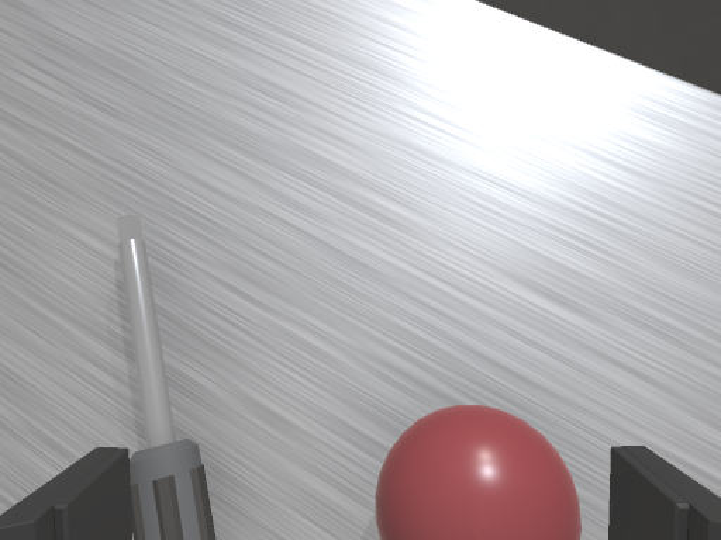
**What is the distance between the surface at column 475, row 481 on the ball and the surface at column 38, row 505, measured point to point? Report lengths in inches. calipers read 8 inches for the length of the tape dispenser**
3.6 inches

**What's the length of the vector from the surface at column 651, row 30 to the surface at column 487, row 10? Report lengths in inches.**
39.8 inches

